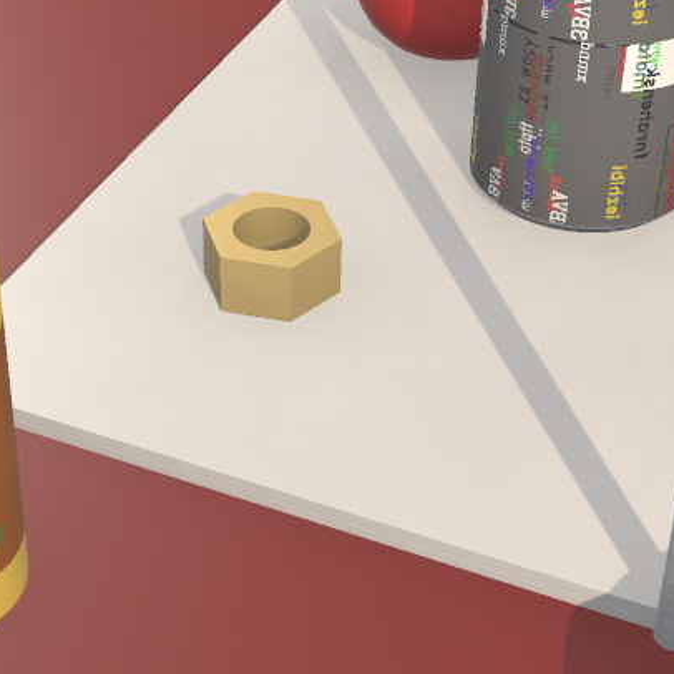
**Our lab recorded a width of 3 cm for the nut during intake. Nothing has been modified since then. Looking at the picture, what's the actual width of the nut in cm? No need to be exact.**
It's 3 cm.

